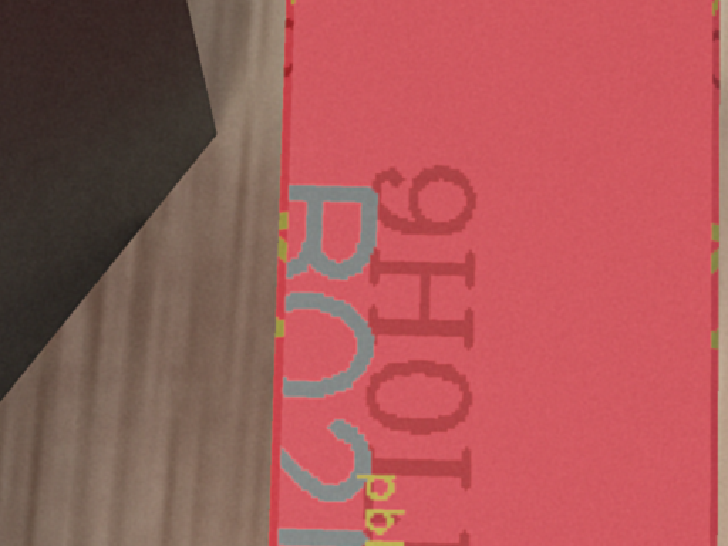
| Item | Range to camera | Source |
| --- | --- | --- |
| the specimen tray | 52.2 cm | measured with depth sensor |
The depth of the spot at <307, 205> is 23 cm.
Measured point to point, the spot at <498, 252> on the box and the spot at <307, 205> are 1.7 cm apart.
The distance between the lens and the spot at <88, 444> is 42.4 cm.
